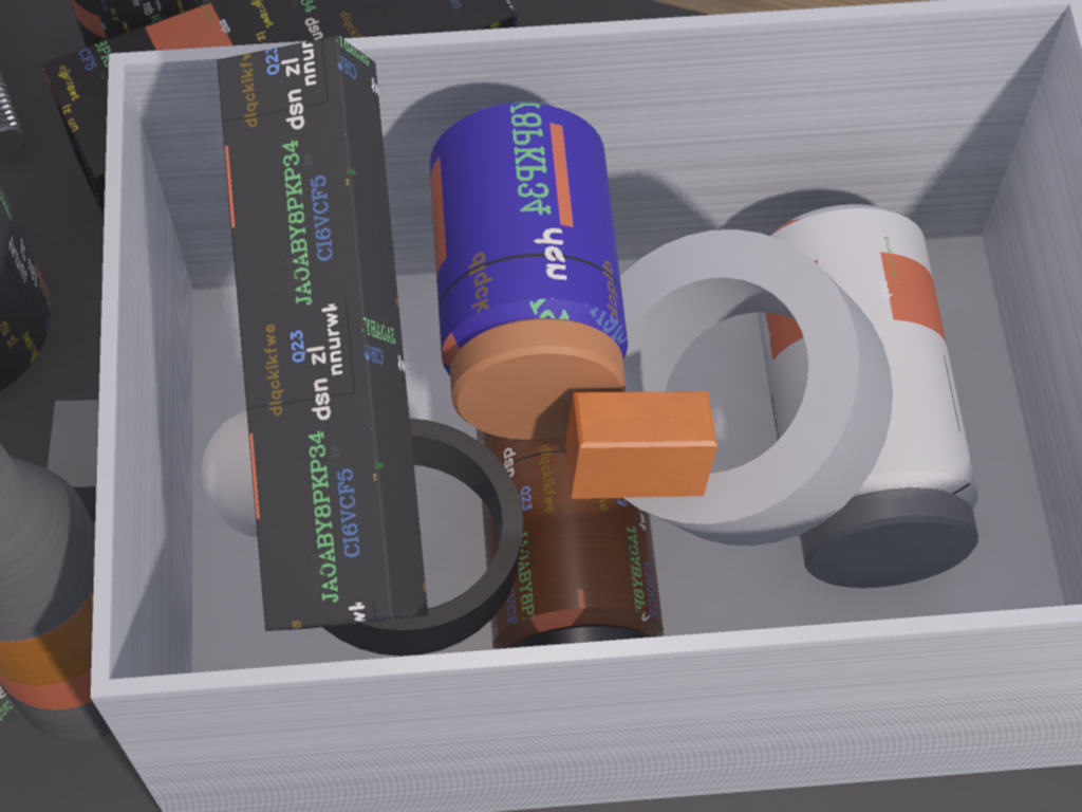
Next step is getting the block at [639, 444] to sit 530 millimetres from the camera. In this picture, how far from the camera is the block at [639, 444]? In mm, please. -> The camera is 672 mm from the block at [639, 444].
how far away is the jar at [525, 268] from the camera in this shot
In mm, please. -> It's about 681 mm away.
